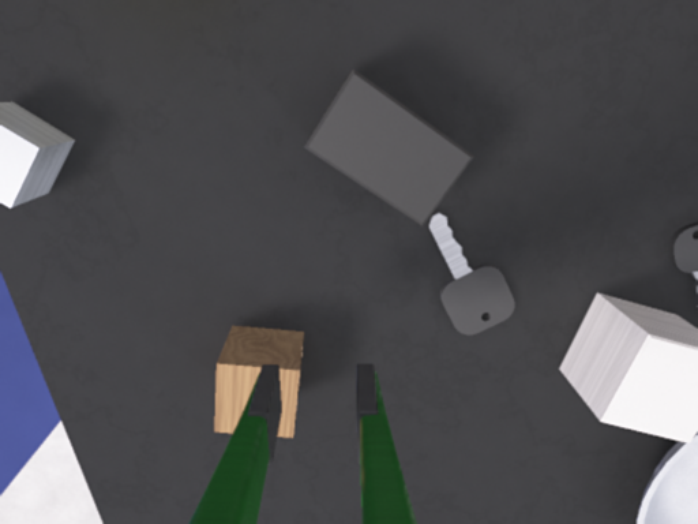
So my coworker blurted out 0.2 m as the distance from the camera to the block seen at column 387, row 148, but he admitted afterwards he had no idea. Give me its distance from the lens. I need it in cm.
15.5 cm
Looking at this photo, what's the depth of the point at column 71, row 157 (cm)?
18.4 cm
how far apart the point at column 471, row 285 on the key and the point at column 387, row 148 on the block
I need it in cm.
7.6 cm
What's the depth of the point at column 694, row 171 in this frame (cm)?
19.3 cm
